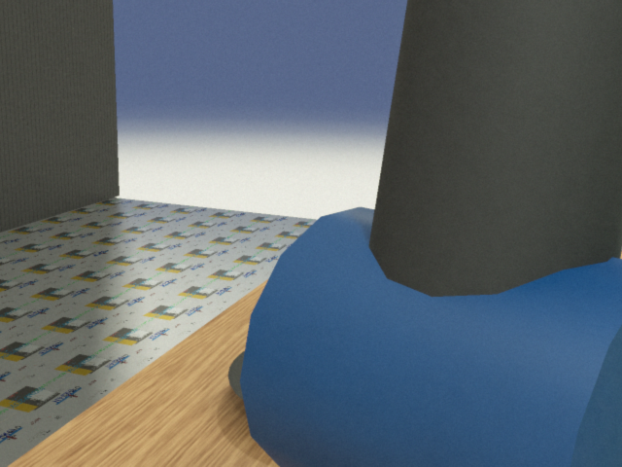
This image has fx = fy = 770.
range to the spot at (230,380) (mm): 526
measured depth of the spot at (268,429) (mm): 224
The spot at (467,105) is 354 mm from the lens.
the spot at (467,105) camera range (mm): 354
